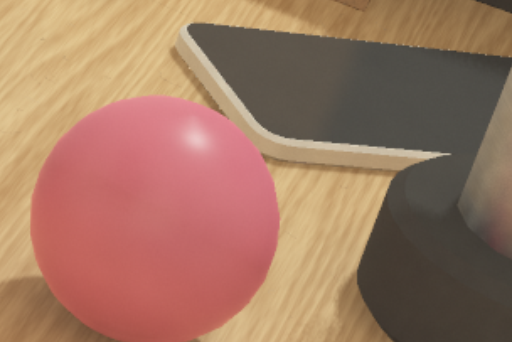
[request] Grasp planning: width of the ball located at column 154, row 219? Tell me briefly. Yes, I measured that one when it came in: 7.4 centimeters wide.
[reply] 7.4 centimeters
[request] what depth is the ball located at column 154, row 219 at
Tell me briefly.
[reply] 98.5 centimeters.
